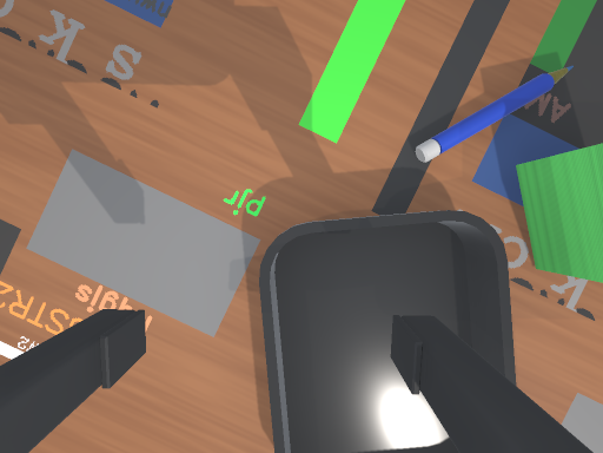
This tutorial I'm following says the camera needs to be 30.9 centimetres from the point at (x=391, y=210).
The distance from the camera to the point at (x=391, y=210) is 14.5 centimetres.
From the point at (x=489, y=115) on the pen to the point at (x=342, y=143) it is 7.4 centimetres.
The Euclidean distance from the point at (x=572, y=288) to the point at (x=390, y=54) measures 16.1 centimetres.
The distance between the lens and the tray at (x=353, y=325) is 14.4 centimetres.
